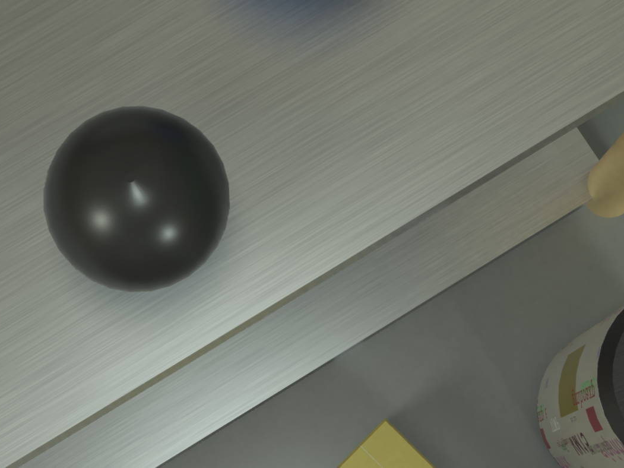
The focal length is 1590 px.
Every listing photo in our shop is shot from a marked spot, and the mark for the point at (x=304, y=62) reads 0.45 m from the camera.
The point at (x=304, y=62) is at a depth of 0.45 m.
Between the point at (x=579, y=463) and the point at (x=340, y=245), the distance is 0.272 m.
